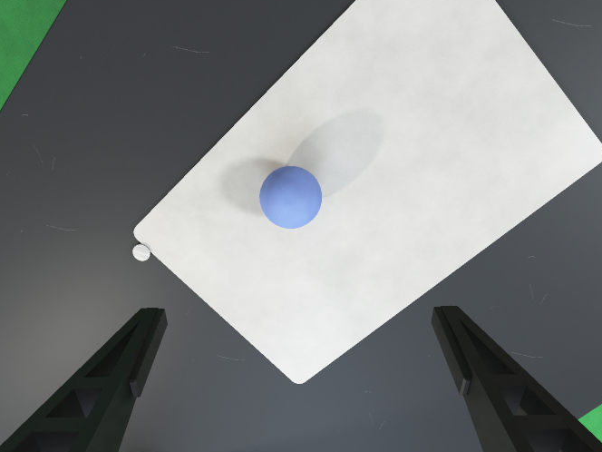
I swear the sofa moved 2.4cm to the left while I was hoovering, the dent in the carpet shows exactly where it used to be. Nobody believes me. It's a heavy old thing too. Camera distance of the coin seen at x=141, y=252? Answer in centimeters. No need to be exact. 45
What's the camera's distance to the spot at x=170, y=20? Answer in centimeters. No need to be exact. 38
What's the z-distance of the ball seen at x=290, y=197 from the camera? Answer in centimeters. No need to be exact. 37
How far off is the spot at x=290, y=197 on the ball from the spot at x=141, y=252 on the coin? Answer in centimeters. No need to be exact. 19
